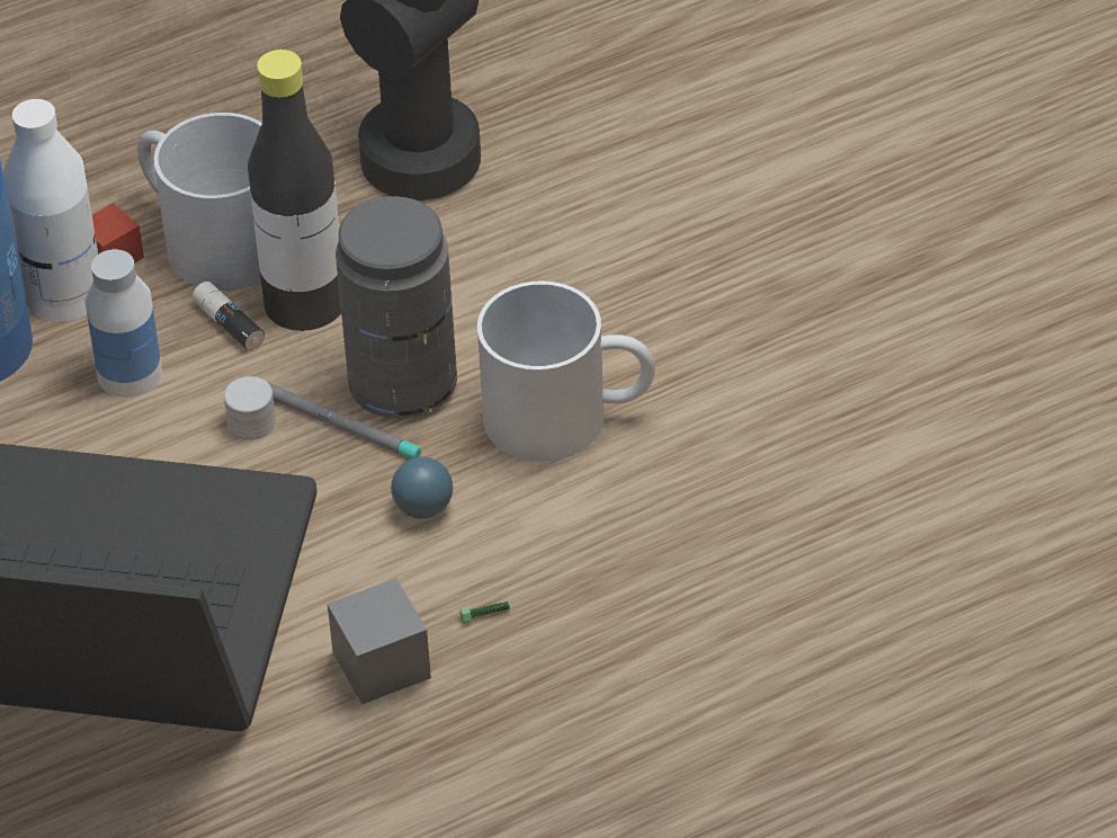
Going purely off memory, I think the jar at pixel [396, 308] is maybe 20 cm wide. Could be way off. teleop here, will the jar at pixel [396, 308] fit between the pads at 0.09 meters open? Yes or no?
yes
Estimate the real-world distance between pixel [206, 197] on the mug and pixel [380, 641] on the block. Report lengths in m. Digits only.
0.41
